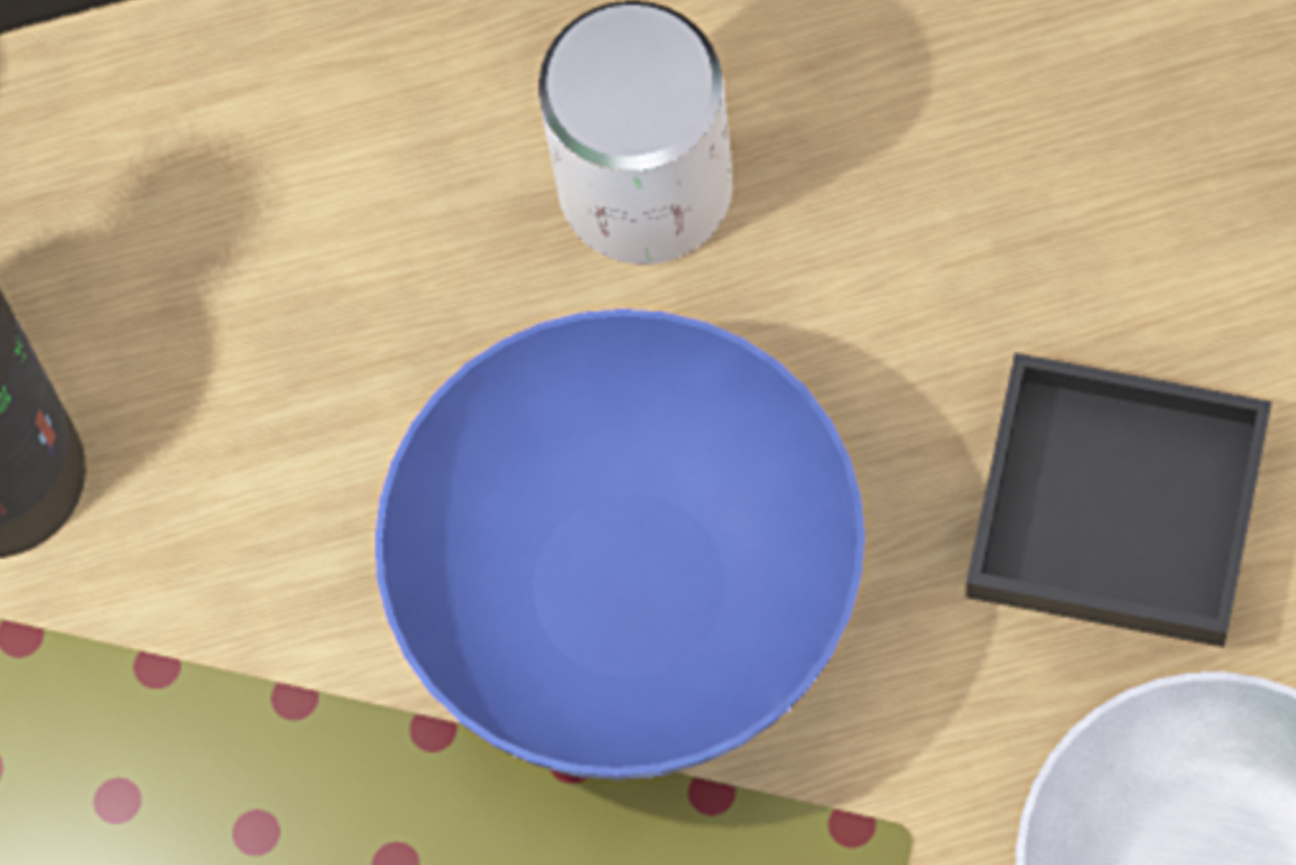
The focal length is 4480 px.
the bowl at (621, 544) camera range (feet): 6.1
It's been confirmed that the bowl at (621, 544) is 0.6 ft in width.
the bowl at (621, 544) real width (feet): 0.6
